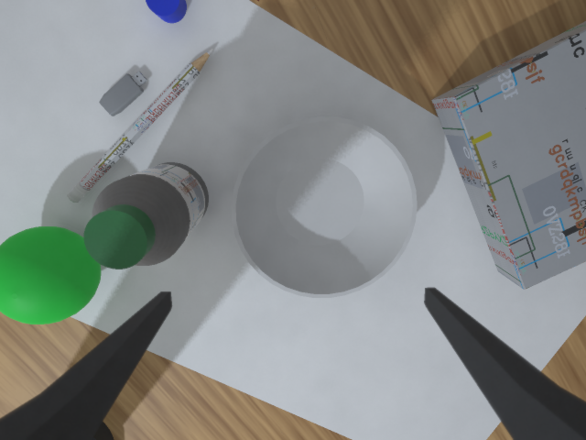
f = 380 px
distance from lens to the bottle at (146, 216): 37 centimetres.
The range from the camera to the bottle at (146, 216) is 37 centimetres.
